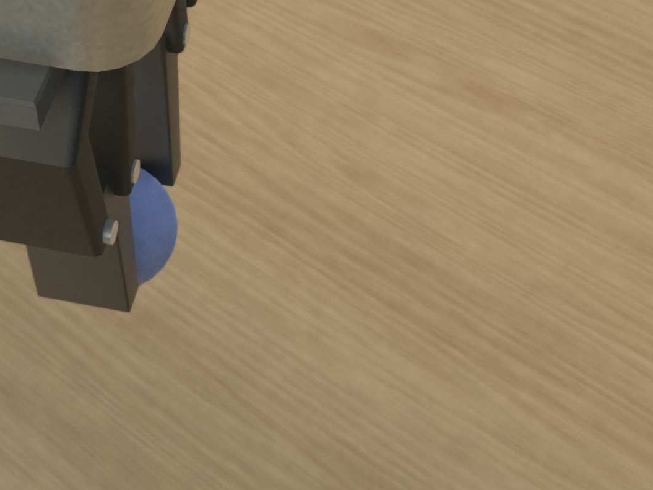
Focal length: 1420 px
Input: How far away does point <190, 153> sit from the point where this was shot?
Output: Maybe 1.619 m.
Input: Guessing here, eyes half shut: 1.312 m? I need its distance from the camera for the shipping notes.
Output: Estimated at 1.619 m.
